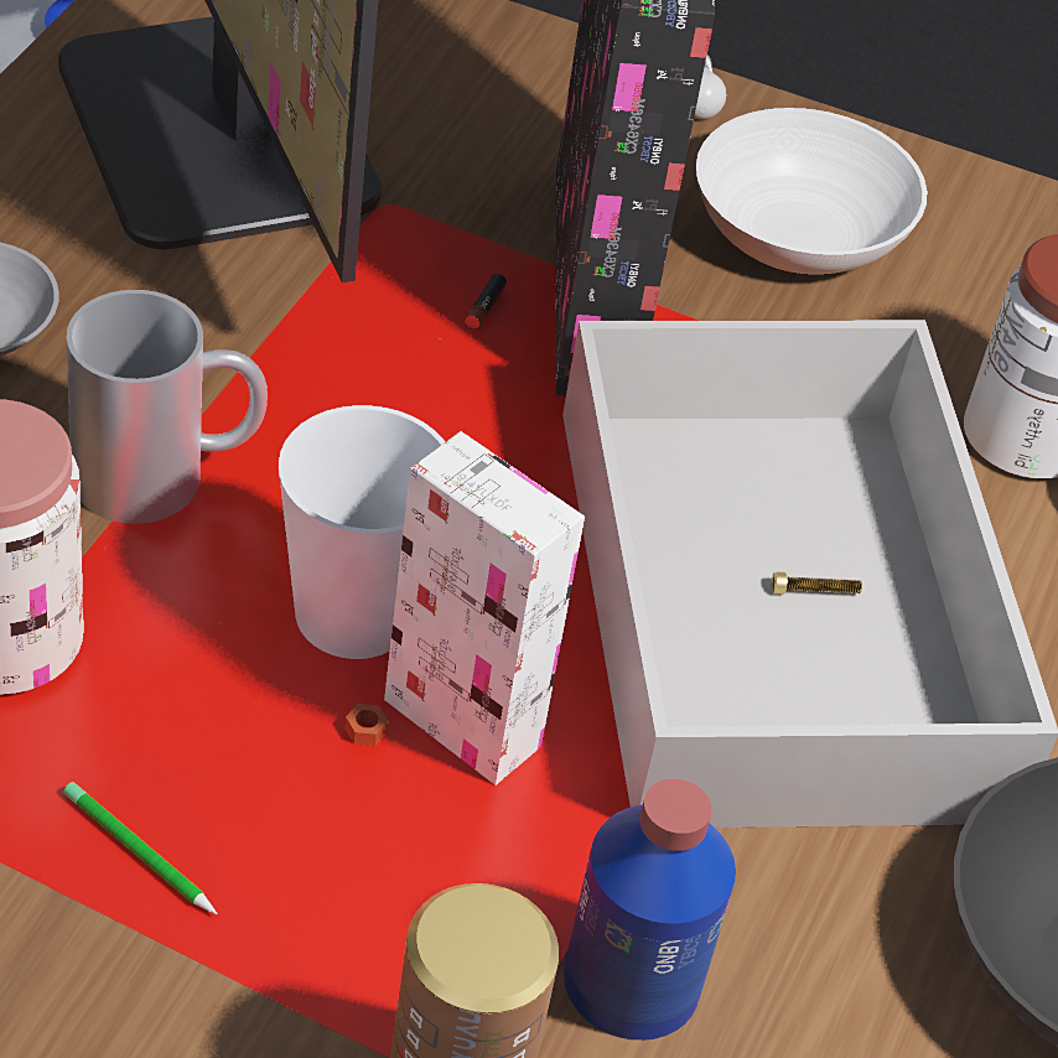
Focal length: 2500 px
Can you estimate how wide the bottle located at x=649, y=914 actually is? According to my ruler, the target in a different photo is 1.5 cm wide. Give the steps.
Depth ~ 113.5 cm
Opposite edges: (581, 888), (719, 928)
Apparent size = sqrt((719 - 581)**2 + (928 - 888)**2) = 144 px
True size = depth * apparent size / focal length = 113.5 * 144 / 2500 = 6.5 cm
